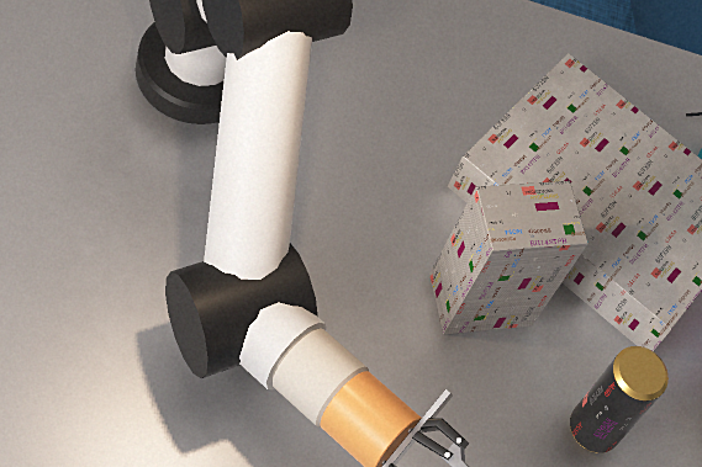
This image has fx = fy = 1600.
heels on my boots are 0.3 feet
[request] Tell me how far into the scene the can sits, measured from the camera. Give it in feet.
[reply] around 4.8 feet
